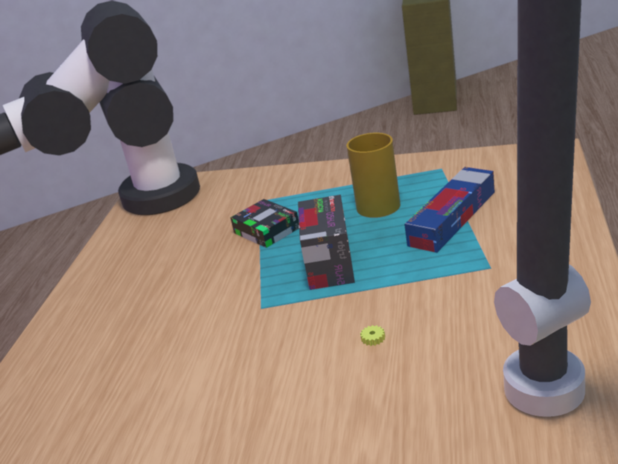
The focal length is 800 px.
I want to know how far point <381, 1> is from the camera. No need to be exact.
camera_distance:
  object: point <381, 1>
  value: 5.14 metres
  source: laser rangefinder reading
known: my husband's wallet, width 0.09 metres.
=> That's 5.14 metres.
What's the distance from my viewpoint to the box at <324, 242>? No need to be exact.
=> Depth: 1.48 metres.
